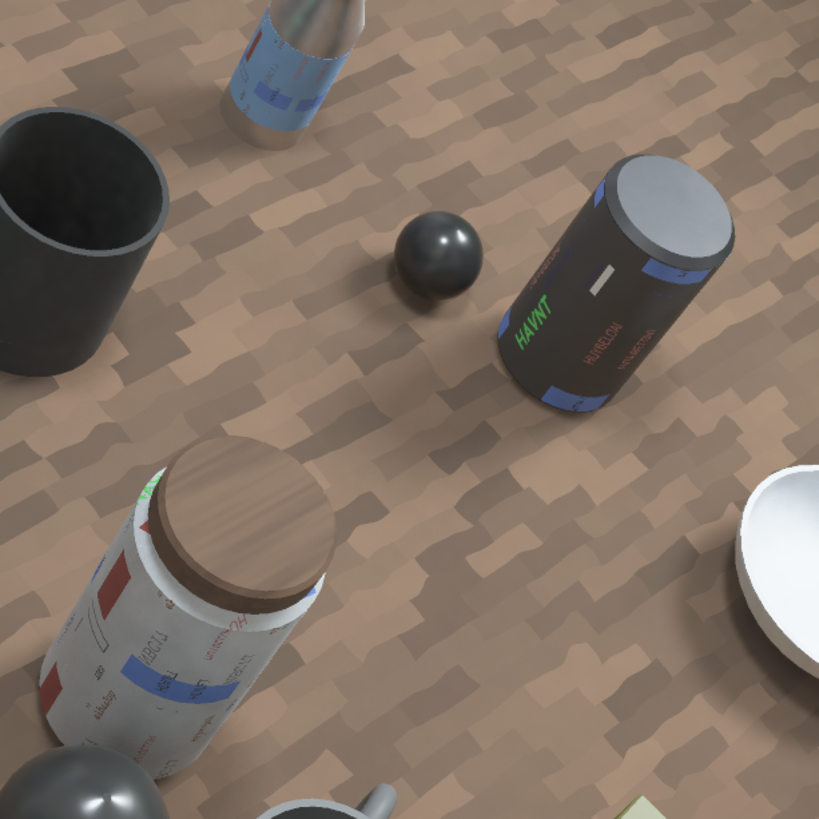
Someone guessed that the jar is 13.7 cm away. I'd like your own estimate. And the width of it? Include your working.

Distance from the camera ≈ 85.2 cm
Edge pixels: (105, 557), (272, 656)
Span in pixels = √((272 − 105)² + (656 − 557)²) = 194 px
Focal length ≈ 2360 px
True span = distance from the camera × span in pixels ÷ focal length = 85.2 × 194 ÷ 2360 = 7.0 cm
